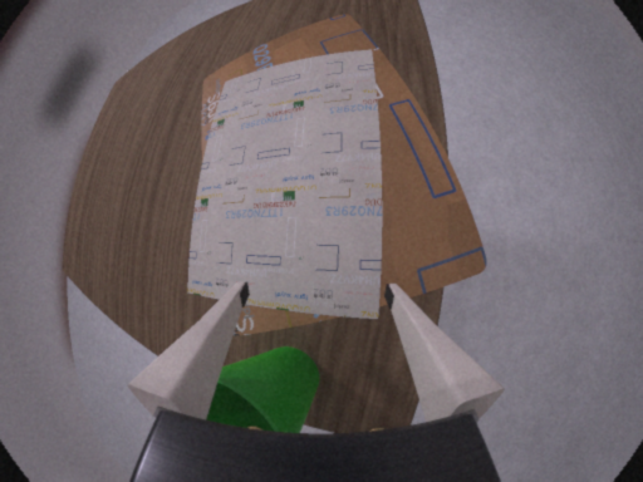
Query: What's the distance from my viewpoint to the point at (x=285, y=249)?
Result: 8.3 inches
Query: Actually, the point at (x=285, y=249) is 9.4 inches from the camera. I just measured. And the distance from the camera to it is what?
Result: 9.4 inches
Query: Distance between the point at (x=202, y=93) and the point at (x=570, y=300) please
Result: 73.4 inches
